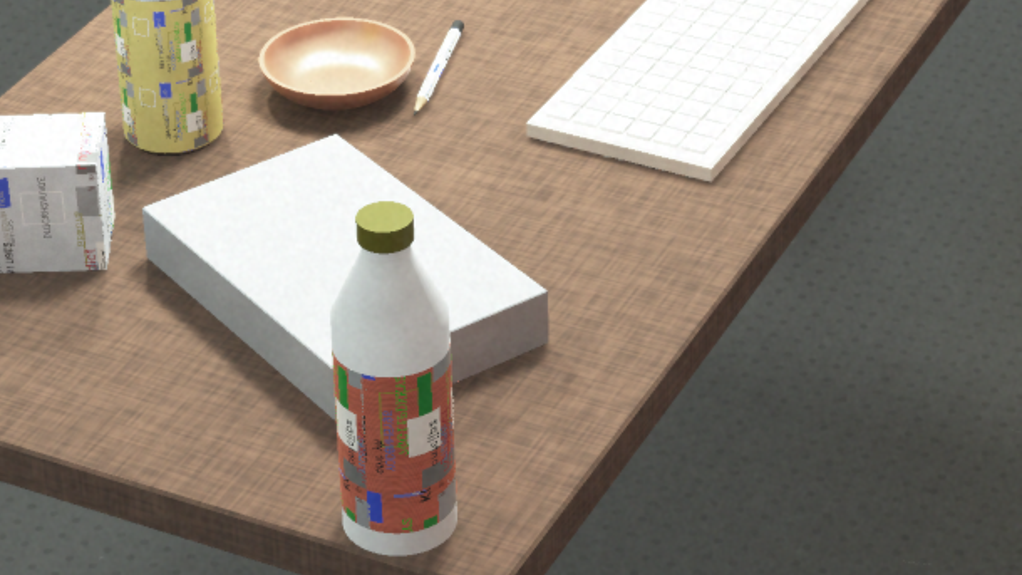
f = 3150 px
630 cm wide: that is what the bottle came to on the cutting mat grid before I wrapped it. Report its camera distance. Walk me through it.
630 cm can't be right, so I'll go by the picture.
Real size ~ 6.1 cm
Opposite edges: (333, 381), (450, 375)
Size in the image = sqrt((450 - 333)**2 + (381 - 375)**2) = 117 px
Distance = focal length * real size / size in the image = 3150 * 6.1 / 117 = 164.2 cm
